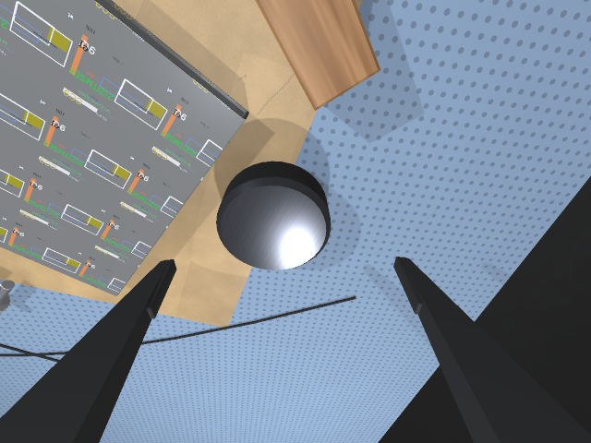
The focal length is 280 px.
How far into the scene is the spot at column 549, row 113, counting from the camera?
19.6 centimeters.
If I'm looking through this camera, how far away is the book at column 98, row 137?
18.2 centimeters from the camera.
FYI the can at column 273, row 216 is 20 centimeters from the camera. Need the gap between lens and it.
The stated value is 20 centimeters.
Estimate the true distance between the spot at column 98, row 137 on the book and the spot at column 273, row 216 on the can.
I get 12.3 centimeters.
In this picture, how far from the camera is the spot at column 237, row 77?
That's 18.1 centimeters.
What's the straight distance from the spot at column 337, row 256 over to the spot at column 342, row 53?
17.6 centimeters
